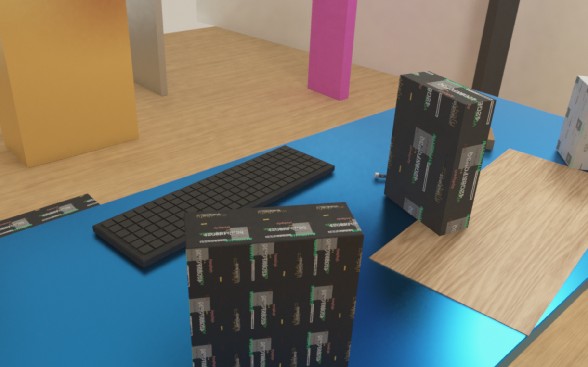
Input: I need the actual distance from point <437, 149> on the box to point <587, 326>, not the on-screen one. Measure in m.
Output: approximately 1.476 meters
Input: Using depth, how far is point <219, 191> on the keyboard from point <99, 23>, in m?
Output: approximately 2.167 meters
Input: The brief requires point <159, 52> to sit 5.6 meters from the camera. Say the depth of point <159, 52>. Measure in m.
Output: approximately 3.673 meters
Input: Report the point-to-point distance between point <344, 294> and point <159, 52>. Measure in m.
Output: approximately 3.419 meters
